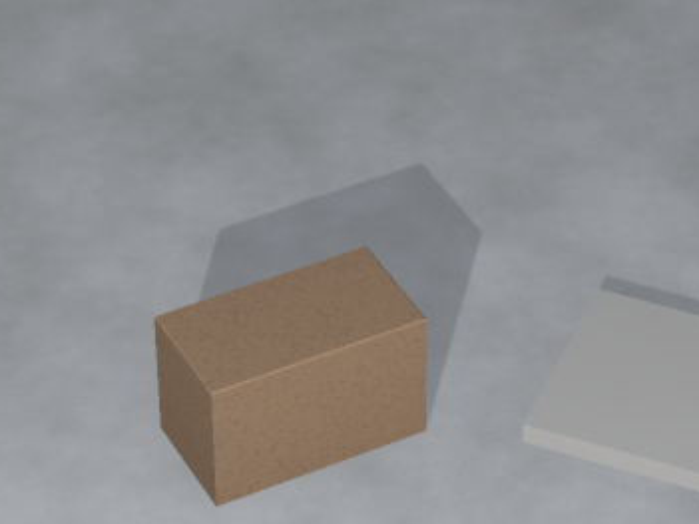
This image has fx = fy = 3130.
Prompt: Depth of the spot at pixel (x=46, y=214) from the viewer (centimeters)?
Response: approx. 129 cm

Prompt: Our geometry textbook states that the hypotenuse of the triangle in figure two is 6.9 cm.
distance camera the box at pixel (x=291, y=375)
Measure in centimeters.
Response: approx. 113.5 cm

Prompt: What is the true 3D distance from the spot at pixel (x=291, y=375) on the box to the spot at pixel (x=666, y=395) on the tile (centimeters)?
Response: approx. 15.2 cm

